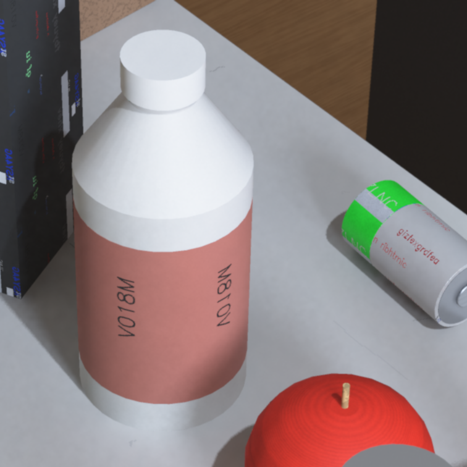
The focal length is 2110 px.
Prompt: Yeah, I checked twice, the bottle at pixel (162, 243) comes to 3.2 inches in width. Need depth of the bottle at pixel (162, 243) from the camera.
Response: The camera is 37.1 inches from the bottle at pixel (162, 243).

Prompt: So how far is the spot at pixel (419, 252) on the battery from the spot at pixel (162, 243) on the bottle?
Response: I get 7 inches.

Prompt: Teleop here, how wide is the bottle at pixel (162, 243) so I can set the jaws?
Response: The stated value is 3.2 inches.

